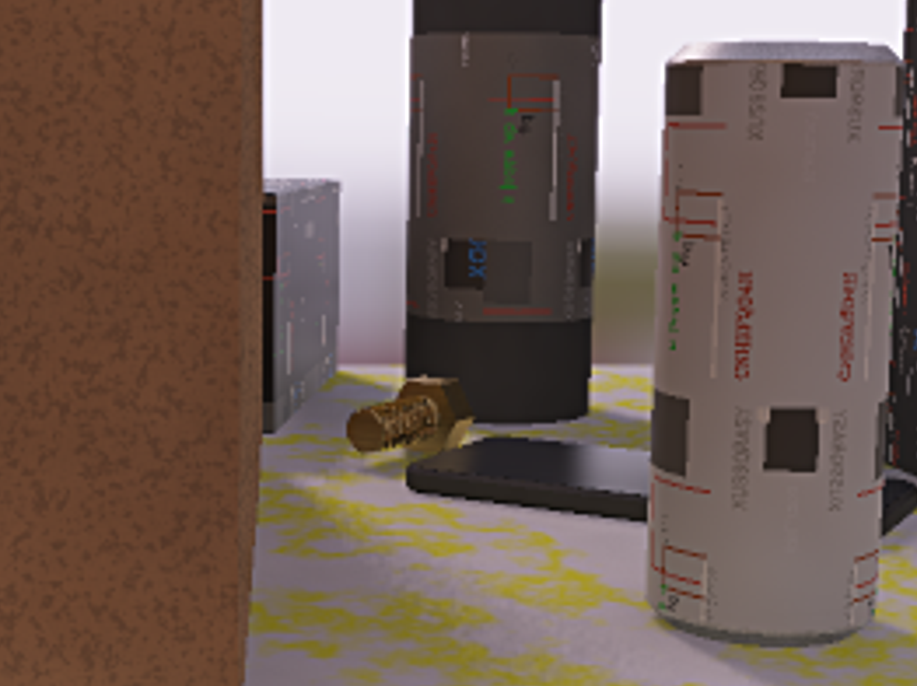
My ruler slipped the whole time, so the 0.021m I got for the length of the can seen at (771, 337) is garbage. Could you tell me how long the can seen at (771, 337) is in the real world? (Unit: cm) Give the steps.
Depth ≈ 38.3 cm
Opposite edges: (763, 646), (786, 44)
Size in the image = √((786 - 763)² + (646 - 44)²) = 602 px
Focal length ≈ 1760 px
Physical size = depth · size in the image / focal length = 38.3 · 602 / 1760 = 13.1 cm
